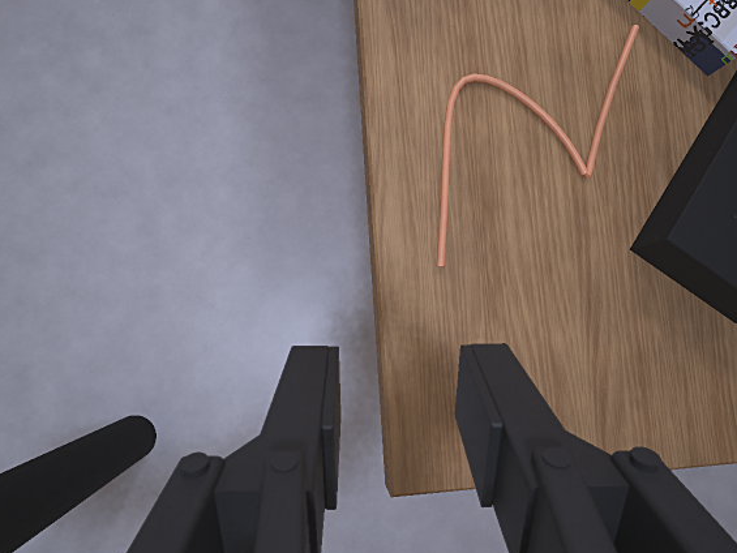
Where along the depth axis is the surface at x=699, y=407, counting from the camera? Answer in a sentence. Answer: The z-distance from the camera to the surface at x=699, y=407 is 12.9 in.
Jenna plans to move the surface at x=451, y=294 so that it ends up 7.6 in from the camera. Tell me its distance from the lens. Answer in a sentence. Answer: Along the camera's viewing axis, the surface at x=451, y=294 is 12.6 in out.
